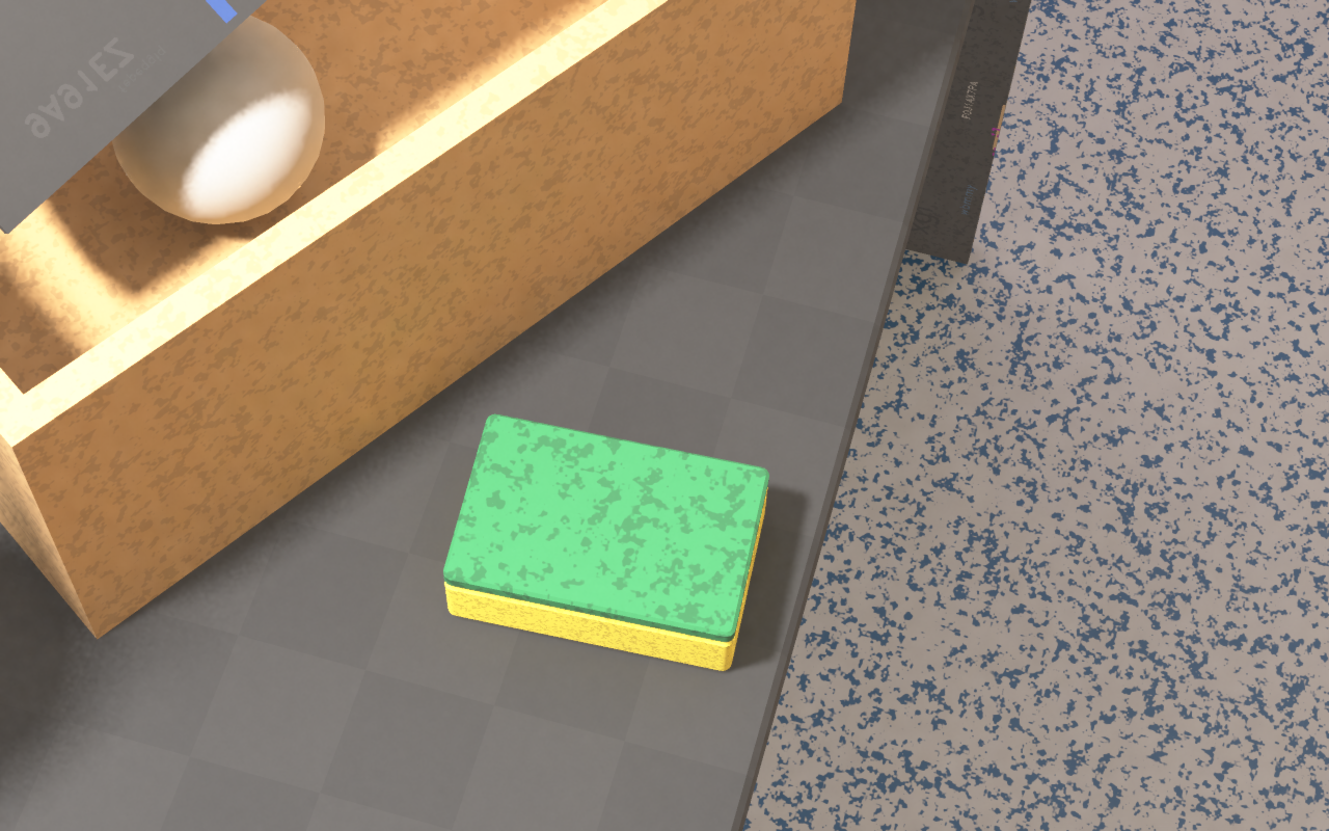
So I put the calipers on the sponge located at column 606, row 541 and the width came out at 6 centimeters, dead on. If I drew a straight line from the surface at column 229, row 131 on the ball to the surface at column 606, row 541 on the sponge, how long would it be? 16.9 centimeters.
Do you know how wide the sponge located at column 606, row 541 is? 6 centimeters.
